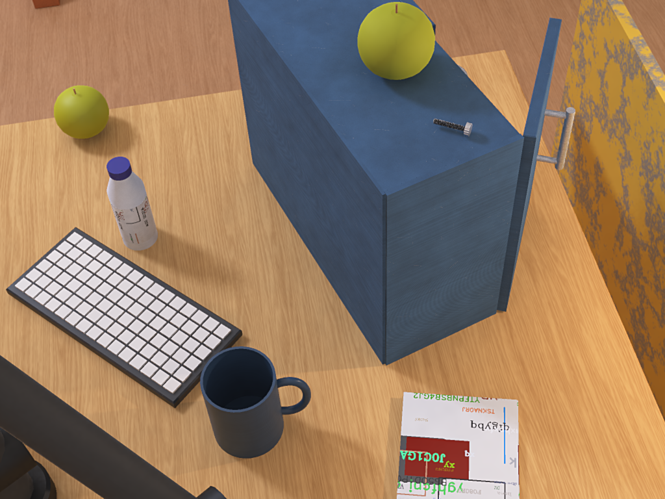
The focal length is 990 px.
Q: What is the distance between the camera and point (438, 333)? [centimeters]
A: 123.7
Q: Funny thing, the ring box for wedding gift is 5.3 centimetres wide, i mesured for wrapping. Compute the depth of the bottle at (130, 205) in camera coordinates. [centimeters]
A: 128.8
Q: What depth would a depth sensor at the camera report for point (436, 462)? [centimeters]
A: 113.9
